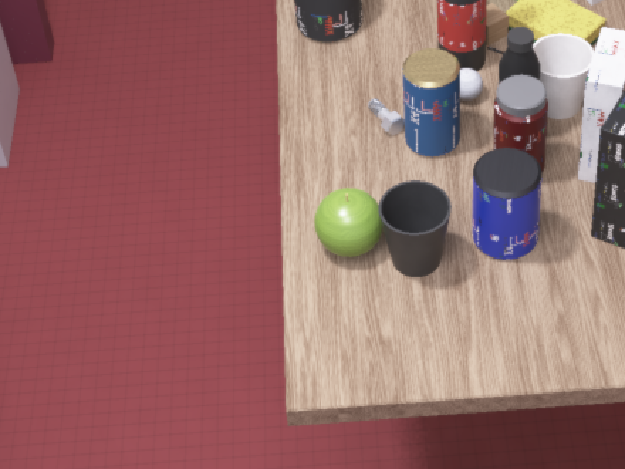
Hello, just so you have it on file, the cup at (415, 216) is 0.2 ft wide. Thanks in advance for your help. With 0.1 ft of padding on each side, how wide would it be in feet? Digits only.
0.4
